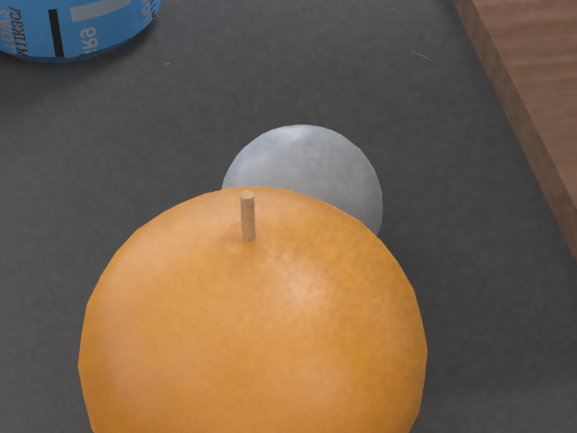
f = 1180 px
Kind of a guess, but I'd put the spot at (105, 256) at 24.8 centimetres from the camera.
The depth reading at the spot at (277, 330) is 20.5 centimetres.
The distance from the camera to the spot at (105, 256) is 30.6 centimetres.
